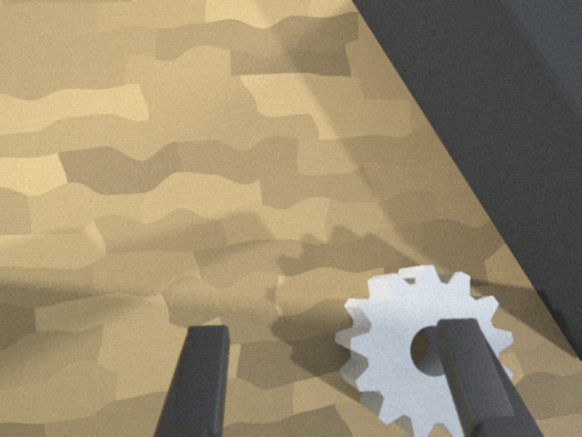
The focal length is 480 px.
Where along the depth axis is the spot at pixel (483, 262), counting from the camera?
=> Roughly 149 millimeters from the viewpoint.
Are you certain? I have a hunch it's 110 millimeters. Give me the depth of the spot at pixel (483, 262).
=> Around 149 millimeters.
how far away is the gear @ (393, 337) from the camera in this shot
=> Around 123 millimeters.
